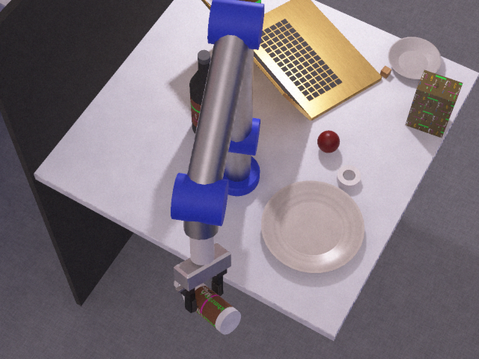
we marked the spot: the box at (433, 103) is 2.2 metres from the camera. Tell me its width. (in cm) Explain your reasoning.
Depth = 220.0 cm (given)
Edge pixels: (414, 97), (452, 110)
Span in pixels = √((452 - 414)² + (110 - 97)²) = 40 px
Focal length ≈ 890 px
Actual span = depth · span in pixels / focal length = 220.0 · 40 / 890 = 9.9 cm
